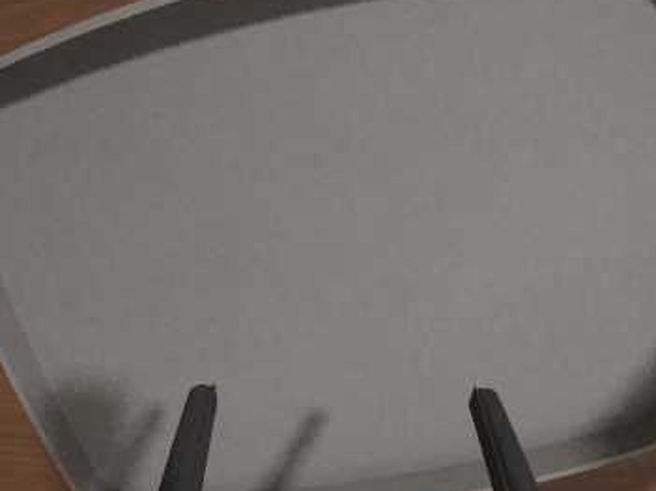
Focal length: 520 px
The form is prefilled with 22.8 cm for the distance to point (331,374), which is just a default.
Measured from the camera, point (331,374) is 19.8 cm away.
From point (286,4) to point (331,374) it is 13.5 cm.
